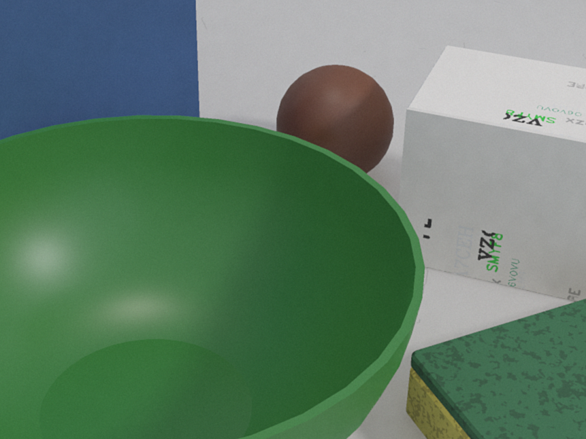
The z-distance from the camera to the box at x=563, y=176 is 429 mm.
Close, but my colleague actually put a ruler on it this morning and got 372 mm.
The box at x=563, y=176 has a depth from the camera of 372 mm.
